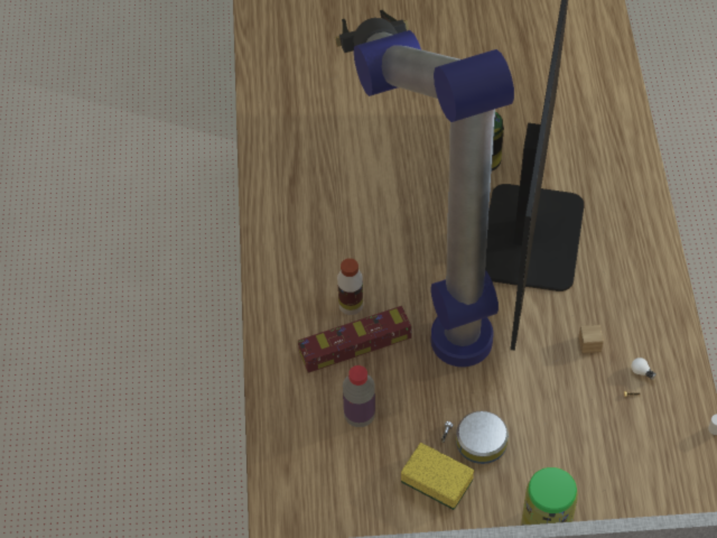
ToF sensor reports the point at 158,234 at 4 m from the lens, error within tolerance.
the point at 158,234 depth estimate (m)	4
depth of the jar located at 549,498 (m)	2.37
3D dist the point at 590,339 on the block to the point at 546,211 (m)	0.3
